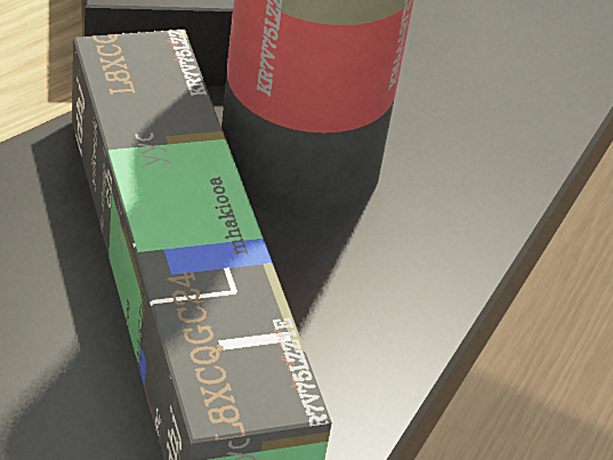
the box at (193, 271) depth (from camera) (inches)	19
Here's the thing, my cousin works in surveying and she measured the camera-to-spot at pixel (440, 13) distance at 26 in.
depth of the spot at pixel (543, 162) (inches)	23
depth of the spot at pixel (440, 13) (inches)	26
